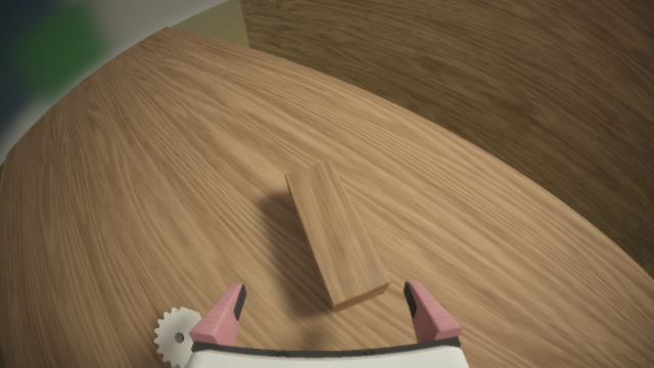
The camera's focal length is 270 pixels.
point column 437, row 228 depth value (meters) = 0.23
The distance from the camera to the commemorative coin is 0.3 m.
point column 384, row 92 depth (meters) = 0.726
